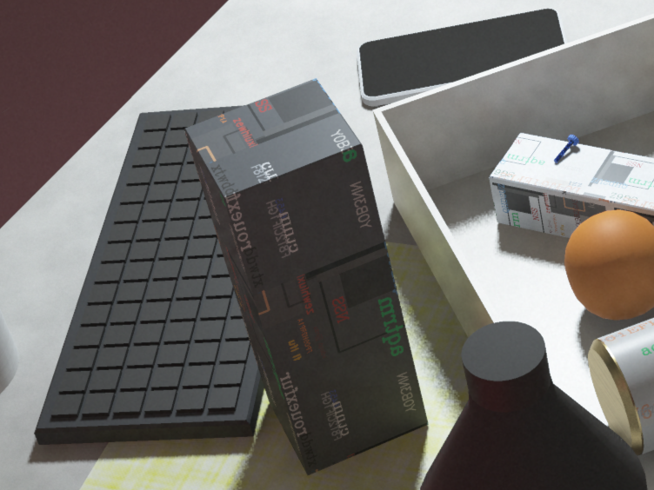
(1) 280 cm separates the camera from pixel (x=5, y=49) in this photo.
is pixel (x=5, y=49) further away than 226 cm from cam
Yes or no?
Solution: yes
